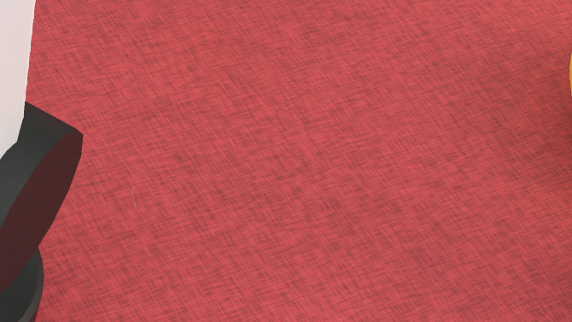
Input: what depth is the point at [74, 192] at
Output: ~45 inches
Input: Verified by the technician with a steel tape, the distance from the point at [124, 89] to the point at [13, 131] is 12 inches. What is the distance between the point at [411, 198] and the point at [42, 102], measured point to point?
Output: ~10.2 inches
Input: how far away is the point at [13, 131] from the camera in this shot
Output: ~35.5 inches
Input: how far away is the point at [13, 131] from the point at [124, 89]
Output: 12 inches
